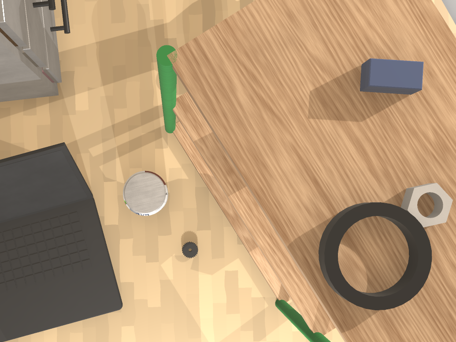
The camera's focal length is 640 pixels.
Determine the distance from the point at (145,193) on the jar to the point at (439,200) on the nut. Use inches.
23.2in
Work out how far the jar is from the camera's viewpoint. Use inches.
44in
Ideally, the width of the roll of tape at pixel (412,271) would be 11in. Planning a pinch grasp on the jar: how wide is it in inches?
3.1in
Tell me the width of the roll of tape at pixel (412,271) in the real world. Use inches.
4.1in
